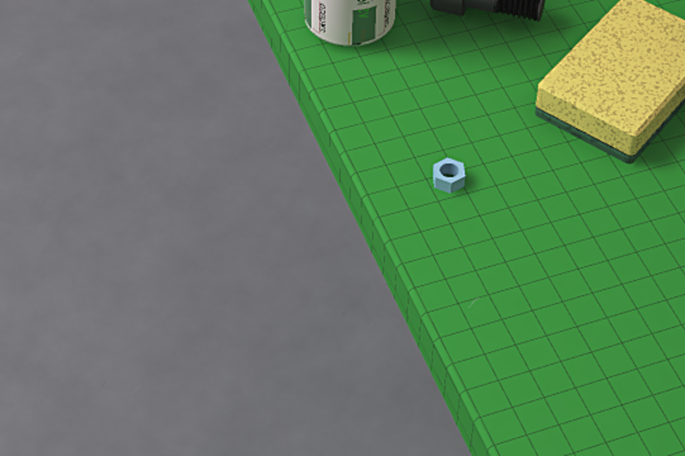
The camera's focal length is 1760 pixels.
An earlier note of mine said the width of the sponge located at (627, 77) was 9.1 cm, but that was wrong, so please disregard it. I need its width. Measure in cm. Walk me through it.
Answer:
Depth: about 98.2 cm
Edge pixels: (584, 38), (673, 117)
Apparent span = sqrt((673 - 584)^2 + (117 - 38)^2) = 119 px
Real span = depth * apparent span / focal length = 98.2 * 119 / 1760 = 6.6 cm
